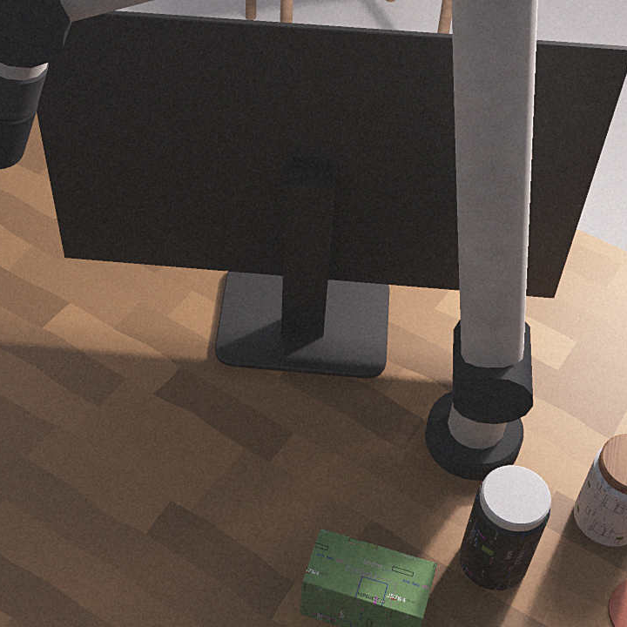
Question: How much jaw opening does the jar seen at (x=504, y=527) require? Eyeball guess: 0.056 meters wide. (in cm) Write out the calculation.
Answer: Distance from the camera ≈ 118.2 cm
Endpoints: (470, 514), (538, 541)
Size in the image = √((538 - 470)² + (541 - 514)²) = 73 px
Focal length ≈ 1150 px
True size = distance from the camera · size in the image / focal length = 118.2 · 73 / 1150 = 7.5 cm
